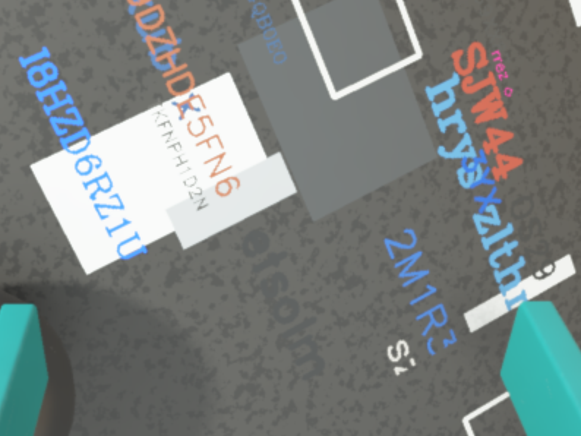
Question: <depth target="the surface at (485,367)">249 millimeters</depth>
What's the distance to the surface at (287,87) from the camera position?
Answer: about 212 millimeters

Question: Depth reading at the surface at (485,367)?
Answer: 249 millimeters

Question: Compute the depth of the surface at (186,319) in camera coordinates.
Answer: about 214 millimeters

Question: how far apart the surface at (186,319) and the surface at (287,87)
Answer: about 72 millimeters

